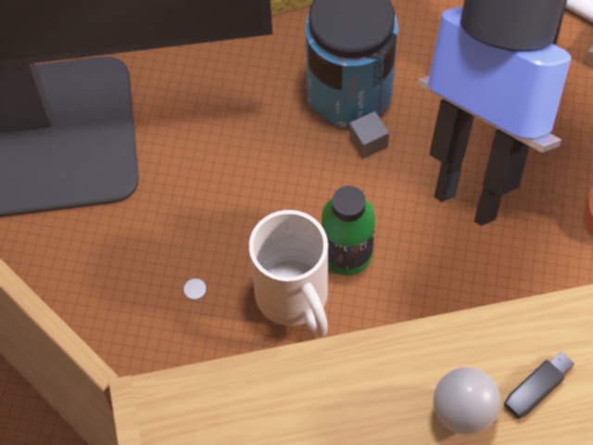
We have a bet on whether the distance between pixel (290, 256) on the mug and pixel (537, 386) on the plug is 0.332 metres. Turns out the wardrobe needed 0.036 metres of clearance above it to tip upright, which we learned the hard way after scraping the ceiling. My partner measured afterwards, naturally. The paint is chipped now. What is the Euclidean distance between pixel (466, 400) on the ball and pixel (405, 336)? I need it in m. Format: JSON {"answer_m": 0.081}
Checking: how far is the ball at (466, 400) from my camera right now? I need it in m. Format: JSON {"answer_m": 0.833}
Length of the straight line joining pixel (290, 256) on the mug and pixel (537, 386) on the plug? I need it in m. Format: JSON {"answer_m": 0.44}
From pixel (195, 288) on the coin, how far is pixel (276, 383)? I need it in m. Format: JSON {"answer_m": 0.398}
